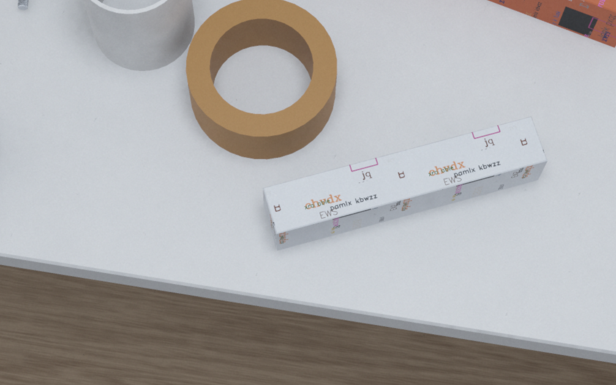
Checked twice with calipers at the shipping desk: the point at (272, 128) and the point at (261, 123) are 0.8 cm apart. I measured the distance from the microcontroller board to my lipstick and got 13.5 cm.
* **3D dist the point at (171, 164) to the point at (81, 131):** 6.7 cm
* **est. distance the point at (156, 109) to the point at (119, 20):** 8.7 cm
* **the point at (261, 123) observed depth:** 95.1 cm
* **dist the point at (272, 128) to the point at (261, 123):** 0.8 cm
